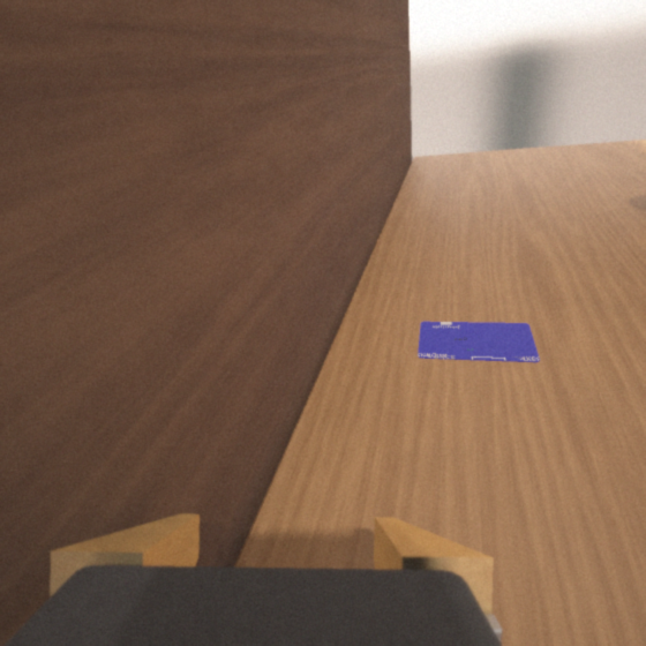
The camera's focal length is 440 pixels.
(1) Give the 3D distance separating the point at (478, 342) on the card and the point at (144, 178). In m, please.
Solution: 0.274 m
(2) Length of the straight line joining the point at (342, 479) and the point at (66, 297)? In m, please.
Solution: 0.177 m
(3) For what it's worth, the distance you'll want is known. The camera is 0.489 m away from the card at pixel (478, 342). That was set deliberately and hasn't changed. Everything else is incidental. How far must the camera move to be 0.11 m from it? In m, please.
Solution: 0.379 m
